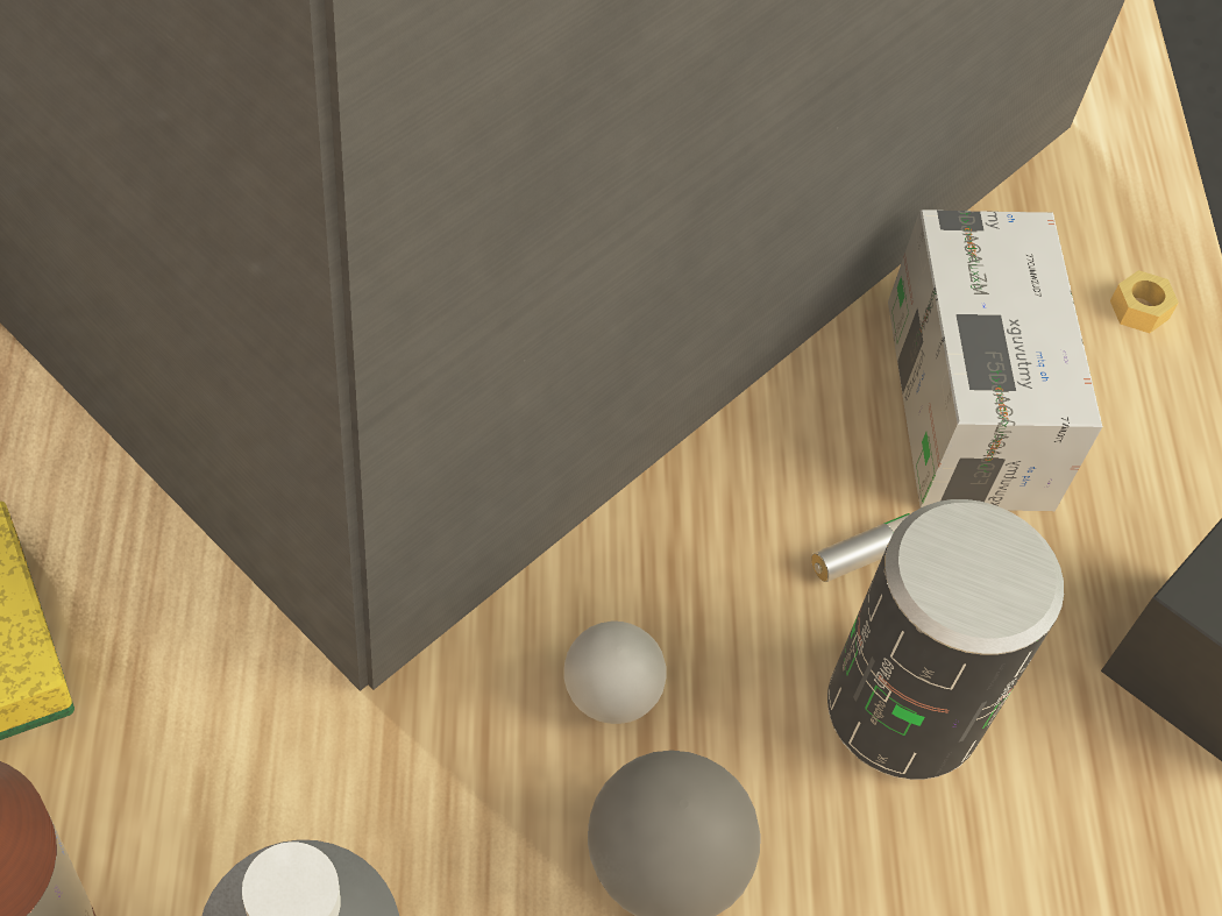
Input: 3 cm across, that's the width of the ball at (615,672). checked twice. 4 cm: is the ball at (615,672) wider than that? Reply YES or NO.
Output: NO
